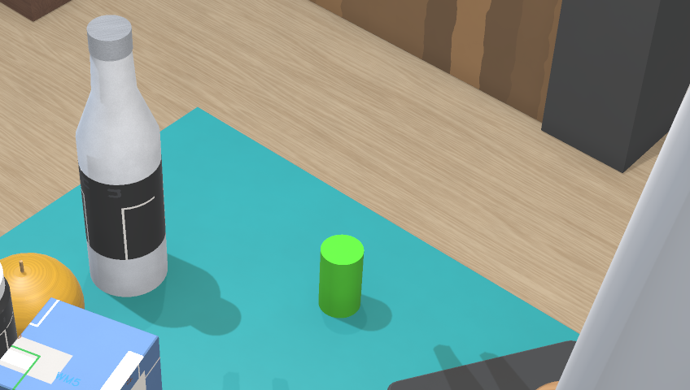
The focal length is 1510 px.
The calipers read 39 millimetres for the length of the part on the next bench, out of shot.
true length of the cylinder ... 65 millimetres
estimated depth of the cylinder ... 1113 millimetres
